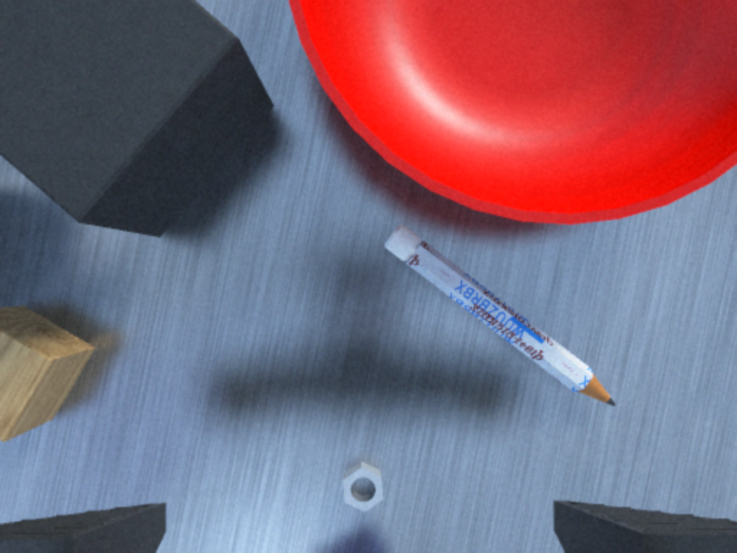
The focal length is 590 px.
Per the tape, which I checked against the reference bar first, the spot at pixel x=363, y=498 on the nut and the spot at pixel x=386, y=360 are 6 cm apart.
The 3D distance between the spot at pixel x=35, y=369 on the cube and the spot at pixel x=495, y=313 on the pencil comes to 18 cm.
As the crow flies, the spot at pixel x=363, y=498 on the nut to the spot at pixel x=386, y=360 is 6 cm.
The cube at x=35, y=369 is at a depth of 22 cm.
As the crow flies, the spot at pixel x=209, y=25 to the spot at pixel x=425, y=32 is 11 cm.
